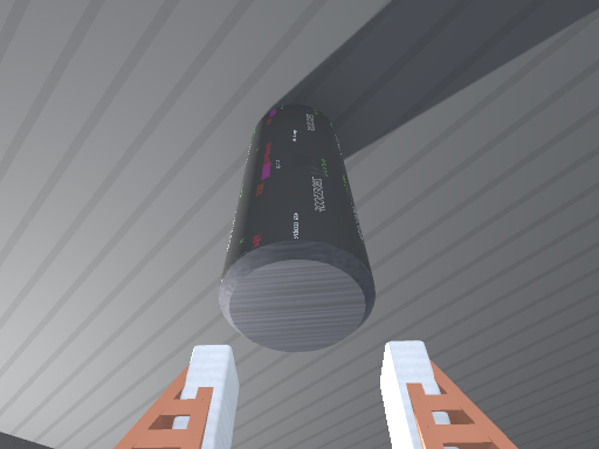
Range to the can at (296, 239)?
roughly 0.113 m
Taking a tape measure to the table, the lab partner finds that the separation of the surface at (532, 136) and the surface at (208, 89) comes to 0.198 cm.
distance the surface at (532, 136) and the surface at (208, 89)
Roughly 0.198 m. The 0.198 cm figure must have the wrong number or unit.
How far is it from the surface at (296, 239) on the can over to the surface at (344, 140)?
roughly 0.135 m
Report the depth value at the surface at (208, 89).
roughly 0.213 m
